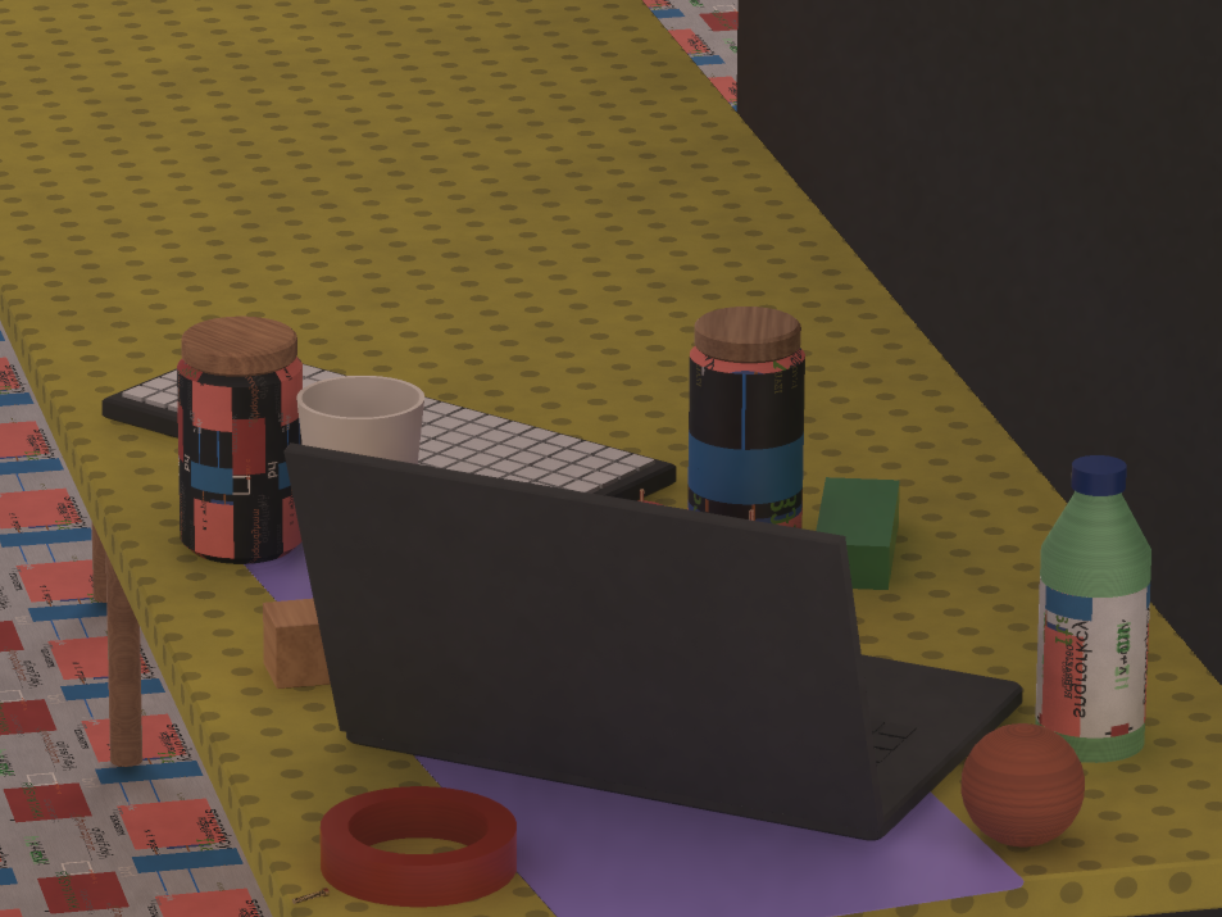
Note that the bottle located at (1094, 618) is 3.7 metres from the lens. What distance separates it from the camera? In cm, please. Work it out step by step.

Depth ≈ 370.0 cm (as stated)
So the depth is 370.0 cm.
